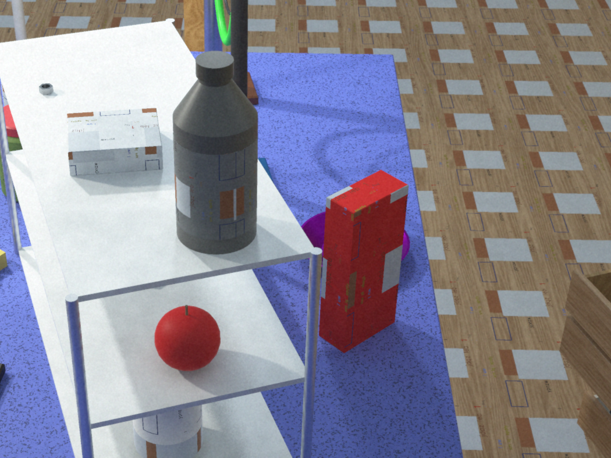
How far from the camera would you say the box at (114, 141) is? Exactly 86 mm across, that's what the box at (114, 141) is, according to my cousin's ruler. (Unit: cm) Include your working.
Real size = 8.6 cm (from the question)
Edge pixels: (67, 144), (161, 138)
Size in pixels = sqrt((161 - 67)**2 + (144 - 138)**2) = 94 px
Focal length ~ 1150 px
Distance = focal length * real size / size in pixels = 1150 * 8.6 / 94 = 105.2 cm
